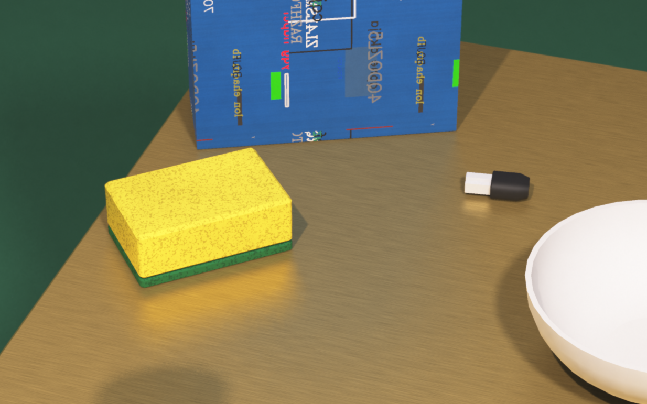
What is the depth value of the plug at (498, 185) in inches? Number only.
45.7
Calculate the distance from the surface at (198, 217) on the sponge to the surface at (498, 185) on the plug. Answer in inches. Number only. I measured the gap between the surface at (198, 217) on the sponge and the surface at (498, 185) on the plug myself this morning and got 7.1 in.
7.1
